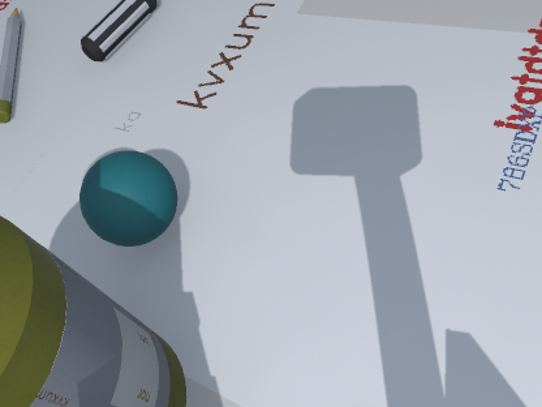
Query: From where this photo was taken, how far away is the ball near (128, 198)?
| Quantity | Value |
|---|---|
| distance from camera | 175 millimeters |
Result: From what you told me, 175 millimeters.
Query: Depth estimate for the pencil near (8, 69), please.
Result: That's 290 millimeters.
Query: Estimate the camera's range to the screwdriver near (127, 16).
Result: 279 millimeters.
